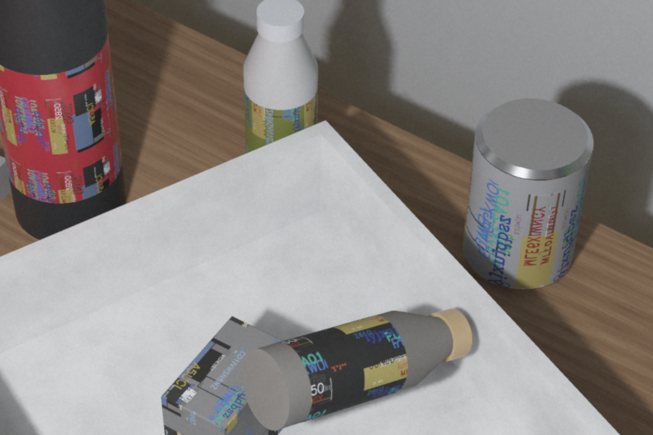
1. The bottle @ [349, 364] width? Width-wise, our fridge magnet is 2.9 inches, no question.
The bottle @ [349, 364]: about 1.8 inches.
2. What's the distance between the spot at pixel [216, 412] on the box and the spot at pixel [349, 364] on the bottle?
Around 3.1 inches.
